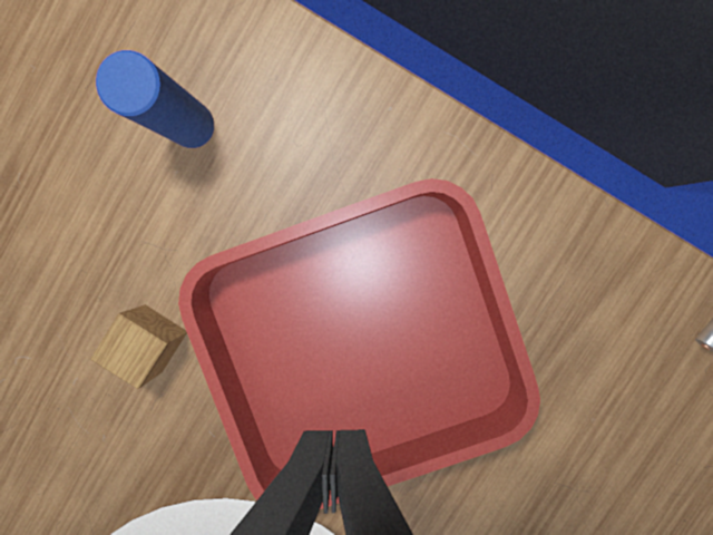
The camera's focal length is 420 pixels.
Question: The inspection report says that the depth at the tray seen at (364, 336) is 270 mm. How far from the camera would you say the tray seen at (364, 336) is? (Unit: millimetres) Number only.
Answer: 270

